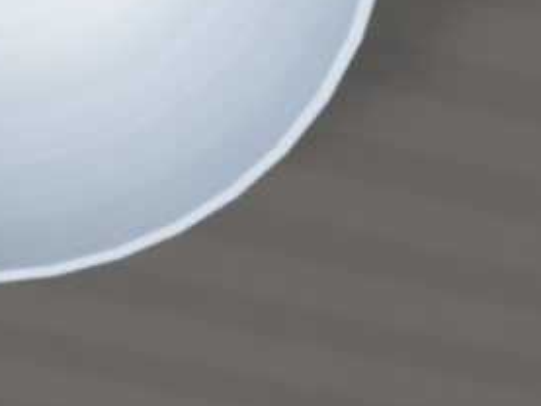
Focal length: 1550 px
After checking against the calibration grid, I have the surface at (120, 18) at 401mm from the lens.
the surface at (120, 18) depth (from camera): 401mm
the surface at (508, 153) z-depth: 449mm
